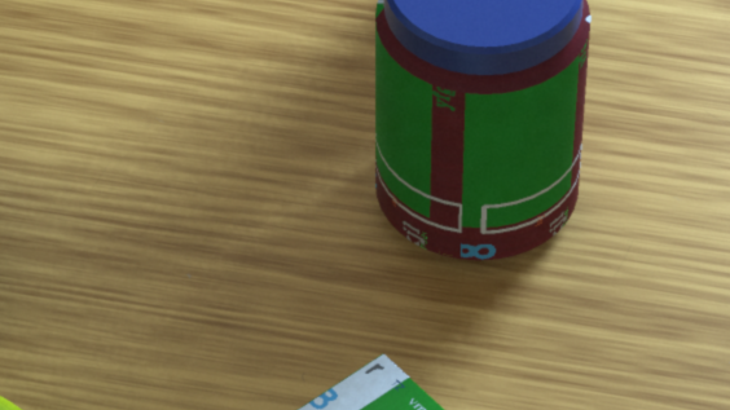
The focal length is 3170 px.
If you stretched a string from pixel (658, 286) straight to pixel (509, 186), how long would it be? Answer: 7.7 centimetres
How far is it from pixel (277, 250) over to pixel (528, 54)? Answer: 15 centimetres
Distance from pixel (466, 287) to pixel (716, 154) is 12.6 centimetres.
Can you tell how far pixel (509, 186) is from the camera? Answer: 123.1 centimetres
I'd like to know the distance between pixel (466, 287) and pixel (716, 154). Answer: 12.6 centimetres
